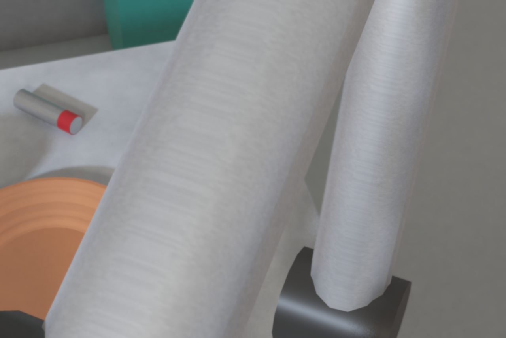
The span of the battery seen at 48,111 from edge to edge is 2 centimetres.
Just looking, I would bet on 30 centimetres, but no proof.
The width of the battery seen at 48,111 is 2 centimetres.
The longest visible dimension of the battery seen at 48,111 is 7 centimetres.
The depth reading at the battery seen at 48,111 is 81 centimetres.
